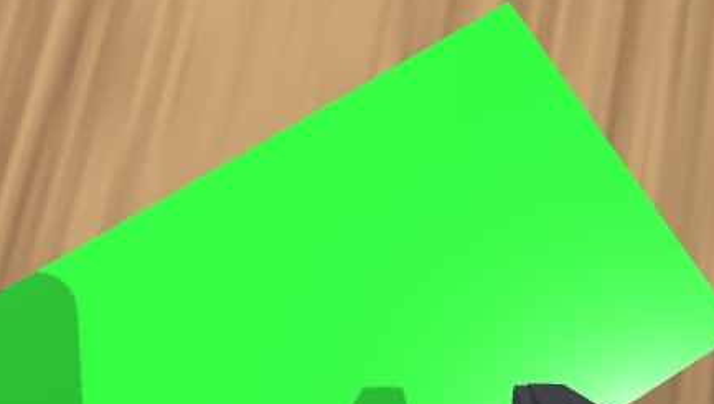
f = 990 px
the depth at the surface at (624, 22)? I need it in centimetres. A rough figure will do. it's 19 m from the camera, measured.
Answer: Roughly 19 centimeters. The 19 m figure must have the wrong number or unit.
